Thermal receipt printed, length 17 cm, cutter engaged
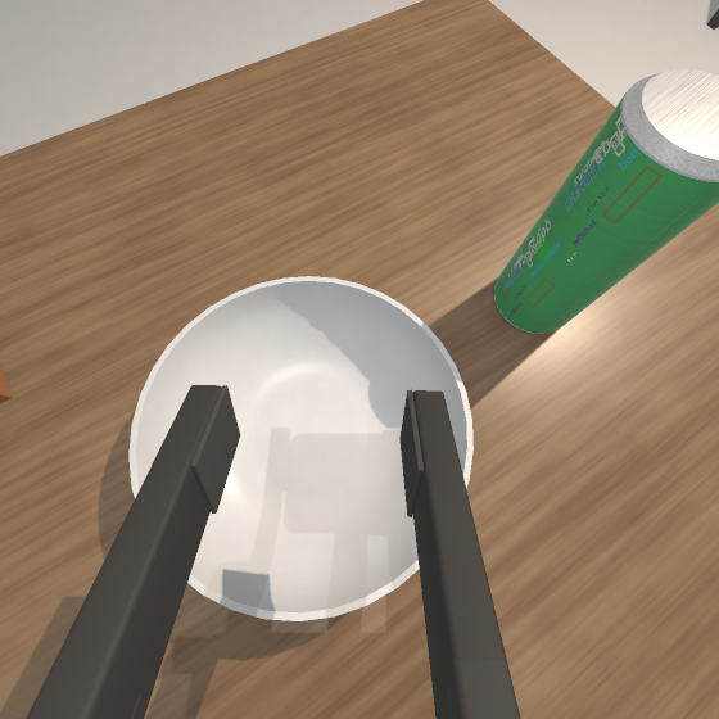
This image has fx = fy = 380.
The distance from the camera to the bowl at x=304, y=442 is 21.6 cm.
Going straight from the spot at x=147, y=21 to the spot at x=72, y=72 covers 32.1 cm.
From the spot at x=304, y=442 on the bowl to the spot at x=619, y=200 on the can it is 18.4 cm.
